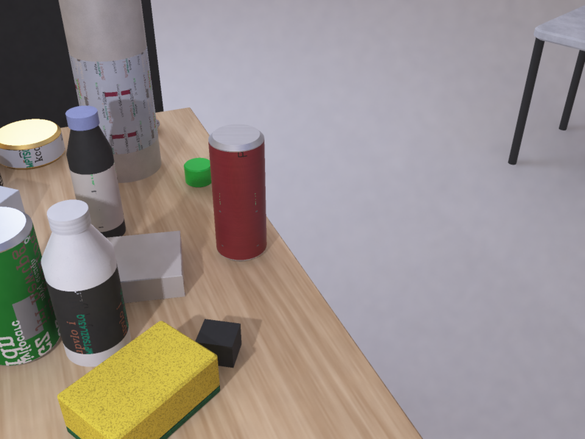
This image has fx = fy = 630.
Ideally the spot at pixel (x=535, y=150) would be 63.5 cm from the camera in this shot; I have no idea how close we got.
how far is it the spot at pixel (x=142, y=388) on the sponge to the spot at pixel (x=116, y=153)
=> About 37.6 cm
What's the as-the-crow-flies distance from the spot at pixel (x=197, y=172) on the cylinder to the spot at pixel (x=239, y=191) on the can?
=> About 17.6 cm
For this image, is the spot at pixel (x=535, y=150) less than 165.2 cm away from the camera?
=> No
